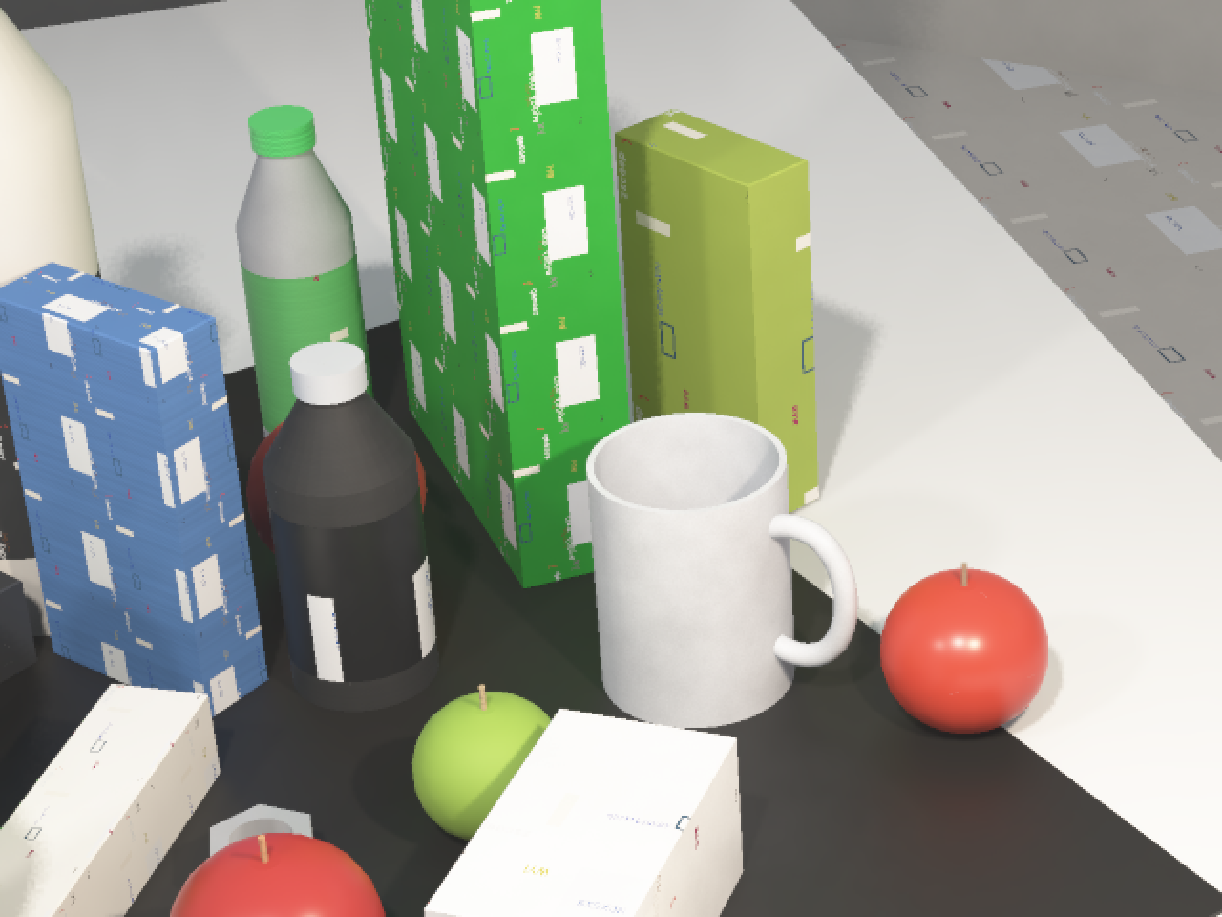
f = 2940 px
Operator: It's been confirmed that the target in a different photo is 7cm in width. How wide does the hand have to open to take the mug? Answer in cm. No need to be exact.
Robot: Approximately 10cm.
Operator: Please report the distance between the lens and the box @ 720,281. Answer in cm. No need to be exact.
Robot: Approximately 131cm.
